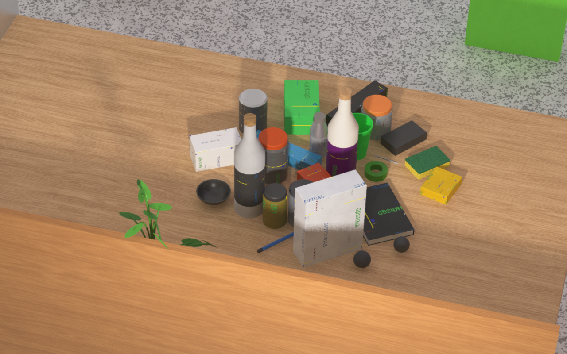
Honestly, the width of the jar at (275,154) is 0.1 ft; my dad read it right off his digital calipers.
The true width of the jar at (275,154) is 0.1 ft.
